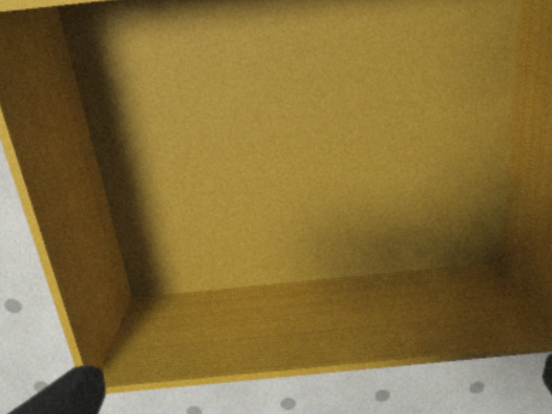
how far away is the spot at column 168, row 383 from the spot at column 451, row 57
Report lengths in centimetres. 16.2
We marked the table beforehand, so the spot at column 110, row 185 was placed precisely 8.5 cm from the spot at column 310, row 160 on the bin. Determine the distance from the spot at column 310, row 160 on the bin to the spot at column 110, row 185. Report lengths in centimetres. 8.5
